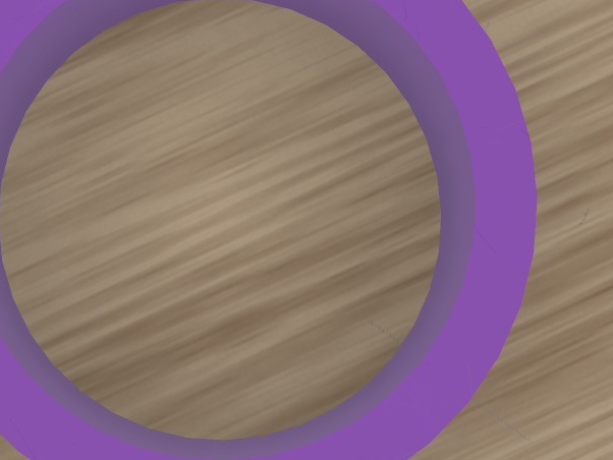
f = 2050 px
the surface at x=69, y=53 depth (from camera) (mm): 349
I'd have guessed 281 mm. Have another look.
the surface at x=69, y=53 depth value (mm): 349
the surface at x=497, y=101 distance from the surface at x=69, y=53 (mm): 82
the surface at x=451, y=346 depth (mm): 305
